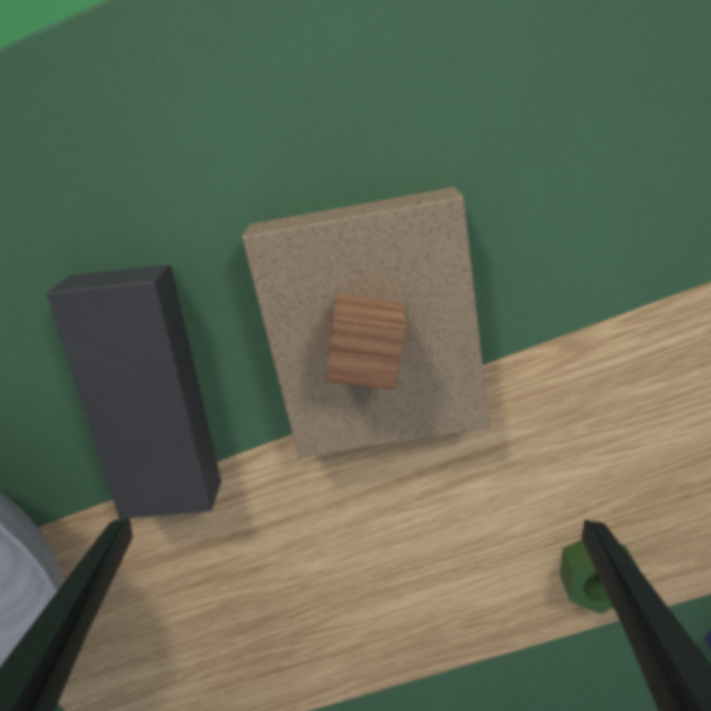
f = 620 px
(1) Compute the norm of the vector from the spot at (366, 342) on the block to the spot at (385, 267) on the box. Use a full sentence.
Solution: The vector from the spot at (366, 342) on the block to the spot at (385, 267) on the box has a length of 40 mm.
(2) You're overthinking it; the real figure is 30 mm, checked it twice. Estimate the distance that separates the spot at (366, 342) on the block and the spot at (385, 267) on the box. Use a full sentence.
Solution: Between the spot at (366, 342) on the block and the spot at (385, 267) on the box, the distance is 30 mm.
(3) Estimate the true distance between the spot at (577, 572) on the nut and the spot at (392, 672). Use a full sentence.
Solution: A string stretched from the spot at (577, 572) on the nut to the spot at (392, 672) would measure 113 mm.
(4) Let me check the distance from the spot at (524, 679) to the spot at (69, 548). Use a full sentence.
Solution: Taking depth into account, the spot at (524, 679) and the spot at (69, 548) are 233 mm apart.
